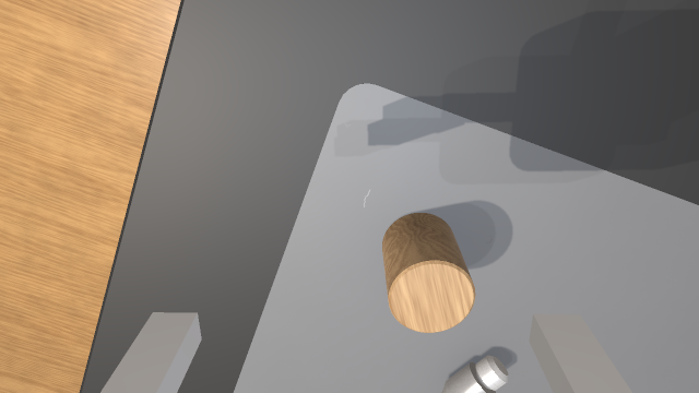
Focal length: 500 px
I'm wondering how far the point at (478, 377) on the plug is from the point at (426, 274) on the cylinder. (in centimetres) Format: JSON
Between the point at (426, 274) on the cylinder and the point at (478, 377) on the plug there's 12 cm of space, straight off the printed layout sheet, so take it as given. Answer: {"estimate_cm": 12}
